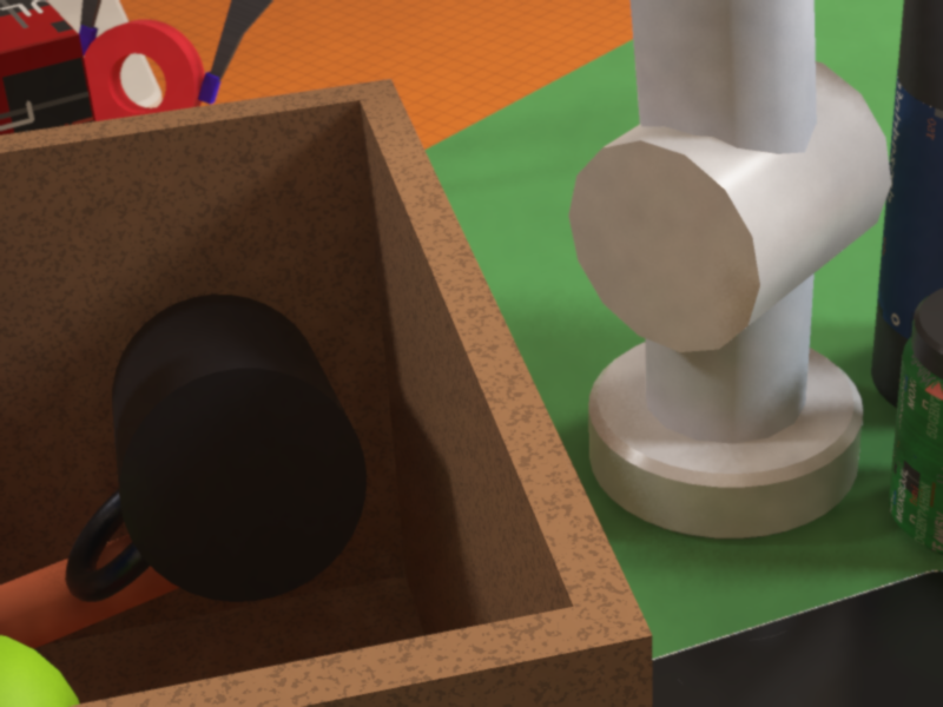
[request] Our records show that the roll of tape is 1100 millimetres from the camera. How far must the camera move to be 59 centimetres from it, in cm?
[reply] 51 centimetres.
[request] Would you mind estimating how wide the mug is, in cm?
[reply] 9.6 centimetres.
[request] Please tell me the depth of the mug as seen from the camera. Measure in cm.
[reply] 63.3 centimetres.
